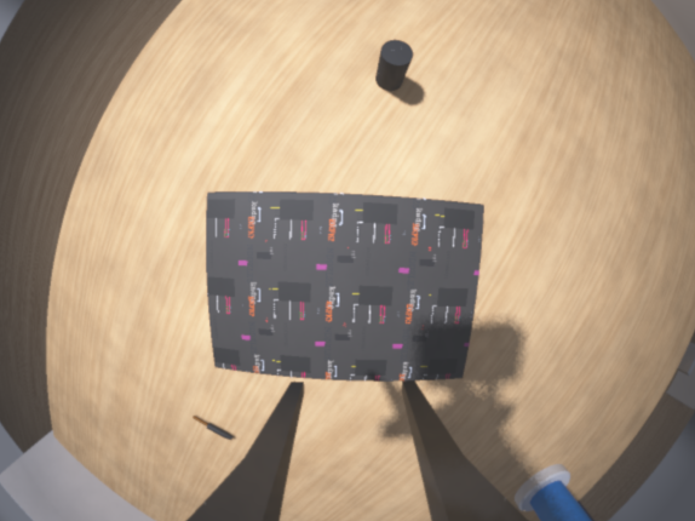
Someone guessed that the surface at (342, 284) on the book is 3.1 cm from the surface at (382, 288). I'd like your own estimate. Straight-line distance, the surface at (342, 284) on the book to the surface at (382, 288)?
Approx. 2.8 cm
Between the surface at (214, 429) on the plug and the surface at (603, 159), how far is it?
Approx. 49.6 cm
